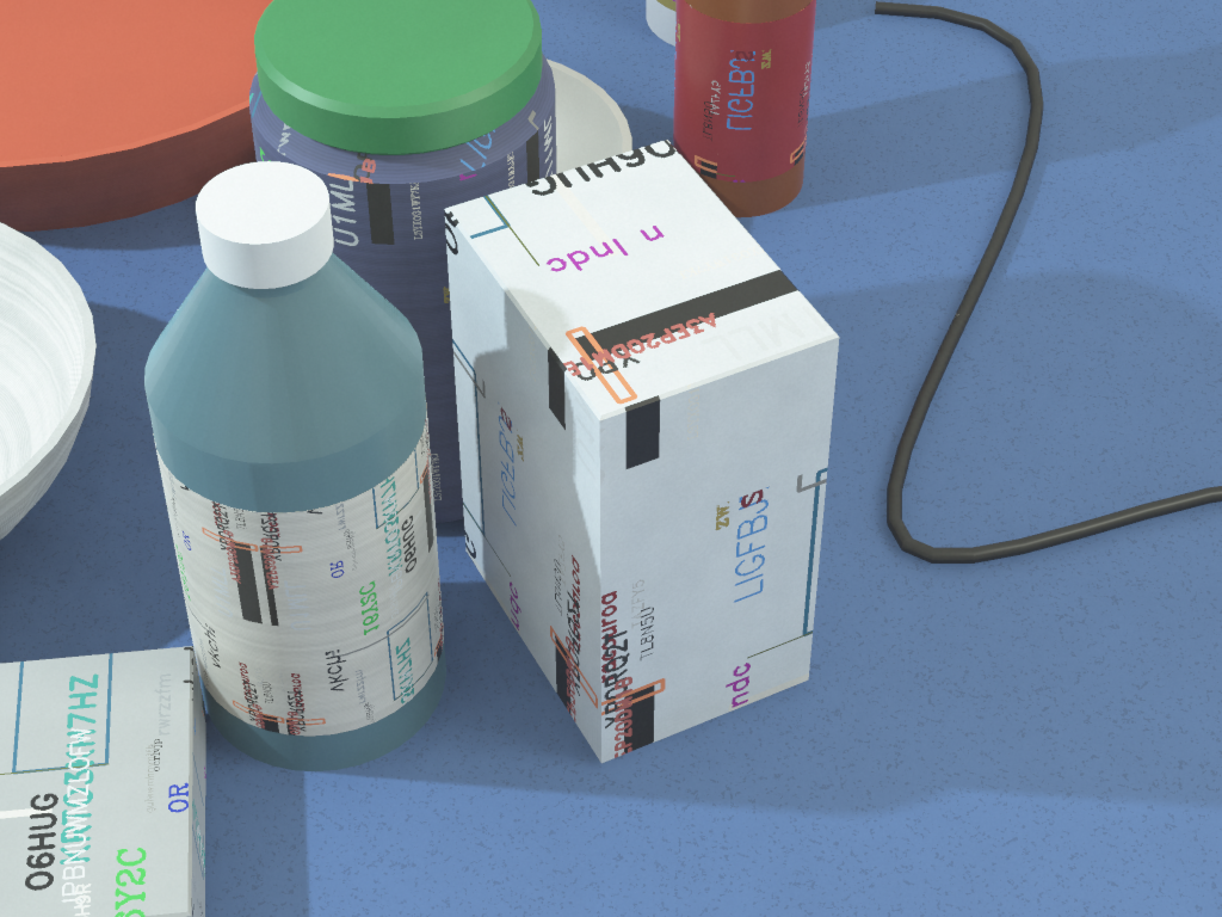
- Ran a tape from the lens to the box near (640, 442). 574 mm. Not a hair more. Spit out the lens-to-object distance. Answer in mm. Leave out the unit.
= 574
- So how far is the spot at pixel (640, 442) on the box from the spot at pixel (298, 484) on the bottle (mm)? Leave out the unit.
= 84
